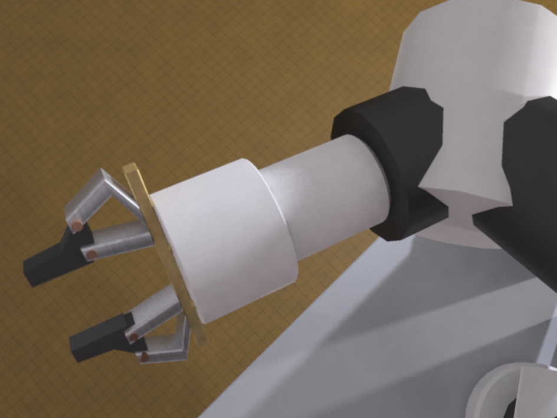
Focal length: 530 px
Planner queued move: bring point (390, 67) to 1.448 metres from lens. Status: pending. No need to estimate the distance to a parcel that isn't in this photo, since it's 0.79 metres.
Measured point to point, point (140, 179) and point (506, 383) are 0.468 metres apart.
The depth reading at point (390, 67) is 1.587 metres.
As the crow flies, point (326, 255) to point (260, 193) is 1.224 metres.
